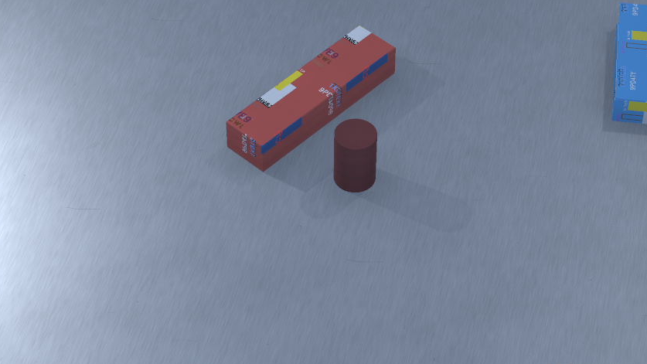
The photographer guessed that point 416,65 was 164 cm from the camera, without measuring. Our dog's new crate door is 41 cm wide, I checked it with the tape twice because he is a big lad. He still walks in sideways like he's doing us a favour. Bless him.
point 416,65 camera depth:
185 cm
